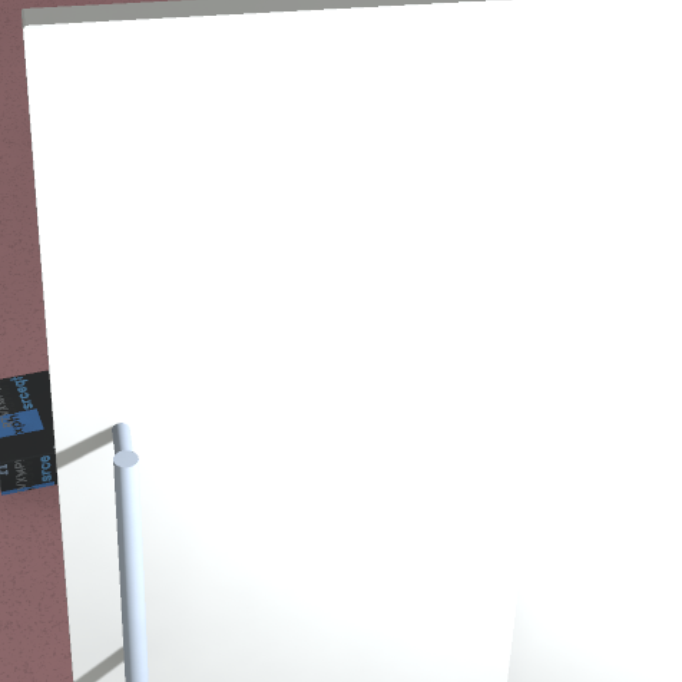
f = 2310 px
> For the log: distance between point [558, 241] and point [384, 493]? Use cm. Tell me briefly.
approx 15.5 cm
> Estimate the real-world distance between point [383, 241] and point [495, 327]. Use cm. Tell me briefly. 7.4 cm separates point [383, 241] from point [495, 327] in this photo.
Straight line: 7.4 cm.
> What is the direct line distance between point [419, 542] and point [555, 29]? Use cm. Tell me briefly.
28.7 cm
